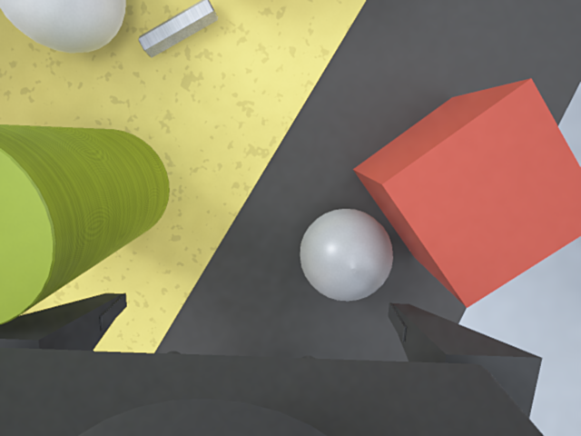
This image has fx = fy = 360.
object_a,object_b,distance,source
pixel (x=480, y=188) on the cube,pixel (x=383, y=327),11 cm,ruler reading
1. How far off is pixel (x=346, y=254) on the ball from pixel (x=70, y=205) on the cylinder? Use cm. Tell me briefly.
10.3 cm
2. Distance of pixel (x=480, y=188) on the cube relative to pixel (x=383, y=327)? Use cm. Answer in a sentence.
That's given as 11 cm.
